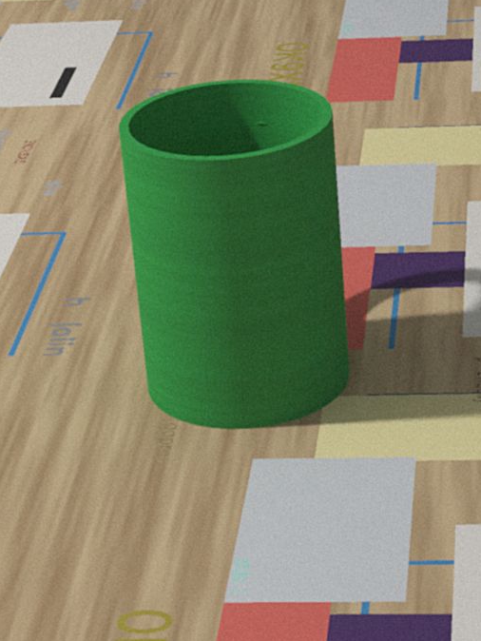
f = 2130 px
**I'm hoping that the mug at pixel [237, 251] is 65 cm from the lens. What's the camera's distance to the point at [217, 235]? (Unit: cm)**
63.6

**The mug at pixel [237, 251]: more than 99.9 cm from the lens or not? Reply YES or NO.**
NO

